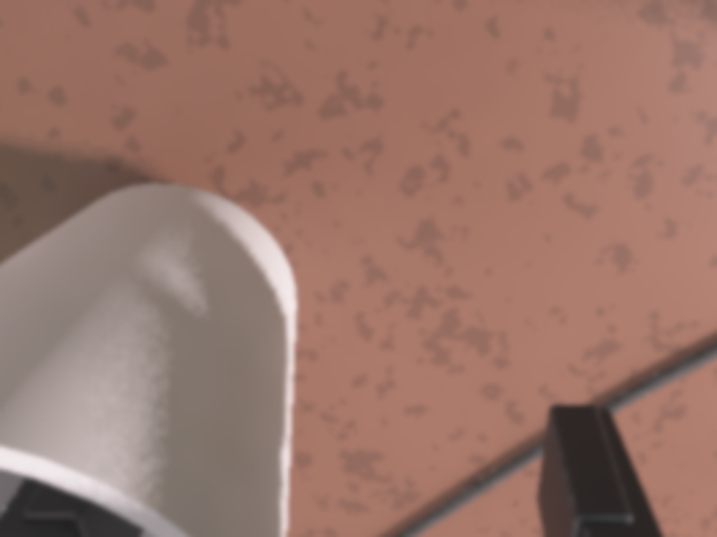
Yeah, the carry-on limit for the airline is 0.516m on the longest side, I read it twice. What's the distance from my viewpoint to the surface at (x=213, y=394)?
0.116m
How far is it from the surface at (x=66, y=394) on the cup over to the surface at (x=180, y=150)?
0.088m
